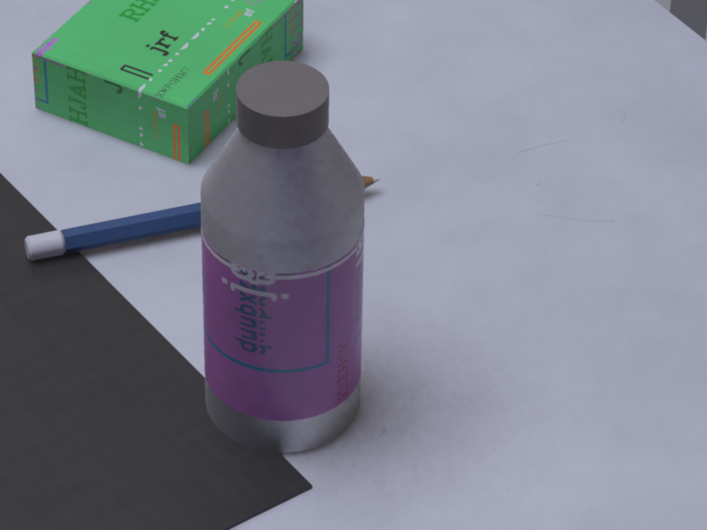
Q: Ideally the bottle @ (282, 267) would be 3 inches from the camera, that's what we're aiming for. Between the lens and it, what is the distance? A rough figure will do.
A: 38 inches
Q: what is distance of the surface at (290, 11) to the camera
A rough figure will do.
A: 46 inches
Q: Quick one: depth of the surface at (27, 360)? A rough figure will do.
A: 41 inches
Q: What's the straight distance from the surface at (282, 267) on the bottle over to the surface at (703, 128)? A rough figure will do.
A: 10 inches
